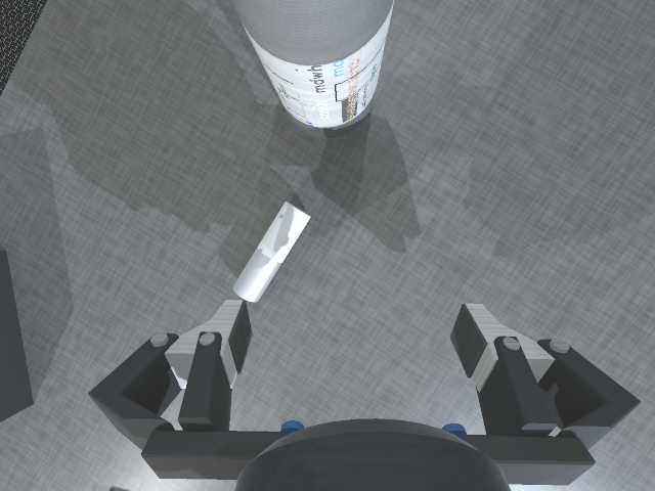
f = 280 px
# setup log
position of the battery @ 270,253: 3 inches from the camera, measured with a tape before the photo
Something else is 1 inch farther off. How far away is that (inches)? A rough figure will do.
4 inches.
